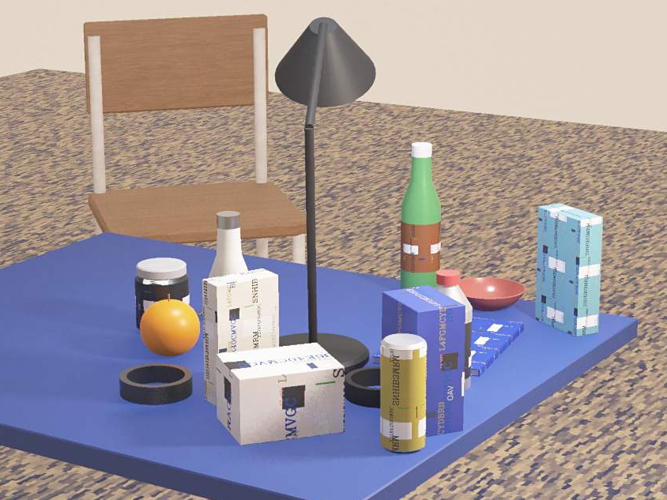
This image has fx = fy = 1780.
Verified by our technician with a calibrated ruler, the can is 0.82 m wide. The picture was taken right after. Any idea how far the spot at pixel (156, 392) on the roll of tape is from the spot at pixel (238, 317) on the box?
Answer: About 0.14 m
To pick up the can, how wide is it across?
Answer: 0.82 m can't be right. It looks like about 0.05 m.
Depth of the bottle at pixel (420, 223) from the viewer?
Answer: About 2.65 m
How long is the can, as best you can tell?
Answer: About 0.14 m
